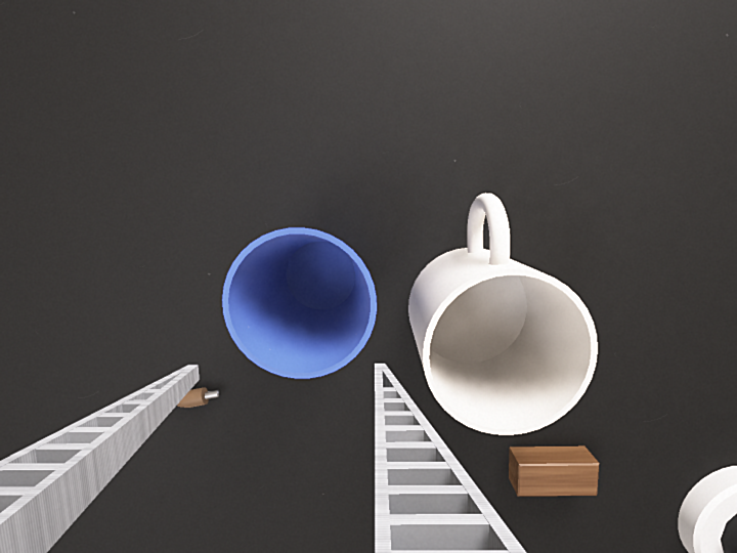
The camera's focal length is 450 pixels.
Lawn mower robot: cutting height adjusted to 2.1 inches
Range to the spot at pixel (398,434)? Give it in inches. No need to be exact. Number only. 4
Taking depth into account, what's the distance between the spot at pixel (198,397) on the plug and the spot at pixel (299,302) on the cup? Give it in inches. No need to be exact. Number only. 4
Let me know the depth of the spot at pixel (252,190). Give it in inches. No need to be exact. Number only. 12
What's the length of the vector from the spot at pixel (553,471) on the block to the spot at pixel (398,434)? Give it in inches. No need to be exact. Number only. 10
